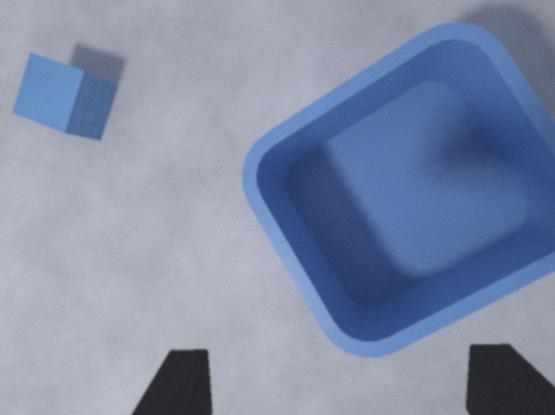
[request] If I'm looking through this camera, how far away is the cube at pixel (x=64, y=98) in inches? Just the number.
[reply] 10.6
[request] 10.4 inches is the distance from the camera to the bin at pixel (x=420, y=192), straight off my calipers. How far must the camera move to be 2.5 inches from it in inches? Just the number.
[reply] 7.9
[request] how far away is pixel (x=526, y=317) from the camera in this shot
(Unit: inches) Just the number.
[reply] 10.1
